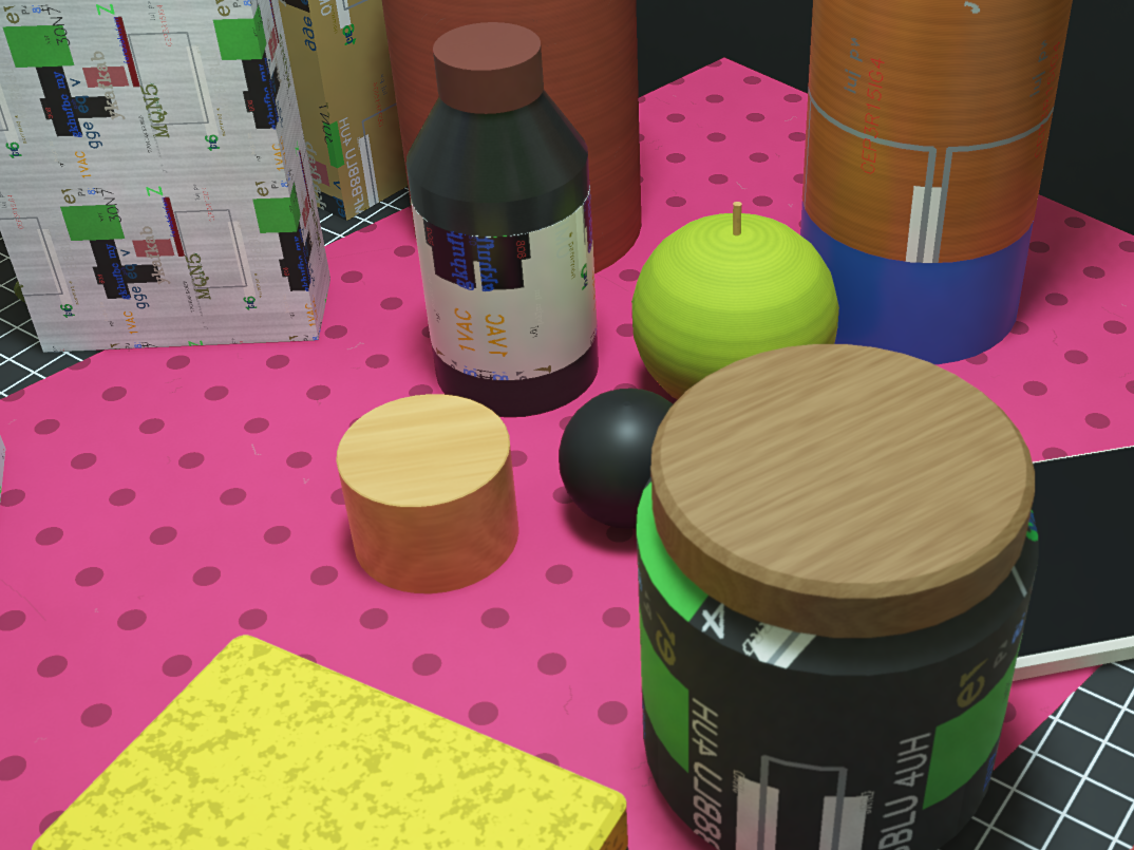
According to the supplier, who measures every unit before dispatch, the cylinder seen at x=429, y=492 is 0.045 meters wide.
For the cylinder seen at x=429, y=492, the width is 0.045 meters.
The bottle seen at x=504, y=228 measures 0.051 meters across.
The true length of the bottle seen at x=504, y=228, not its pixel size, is 0.119 meters.
